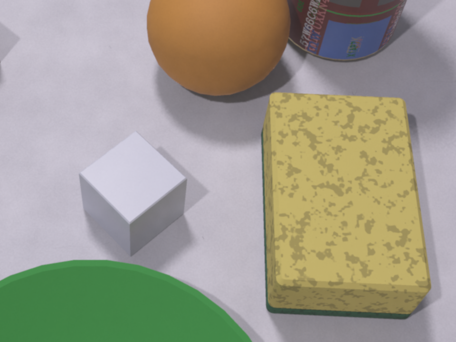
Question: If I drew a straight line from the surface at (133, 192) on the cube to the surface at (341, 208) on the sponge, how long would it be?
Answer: about 9 cm

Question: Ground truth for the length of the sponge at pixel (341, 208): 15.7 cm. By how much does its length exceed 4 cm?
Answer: 11.7 cm

